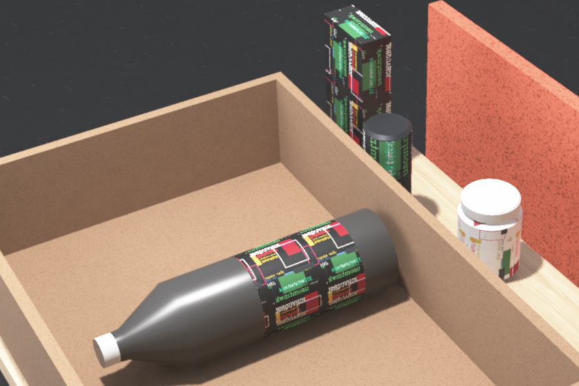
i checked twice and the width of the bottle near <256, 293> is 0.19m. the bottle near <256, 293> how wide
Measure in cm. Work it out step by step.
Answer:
Actual span = 19.0 cm (from the question)
Answer: 19.0 cm
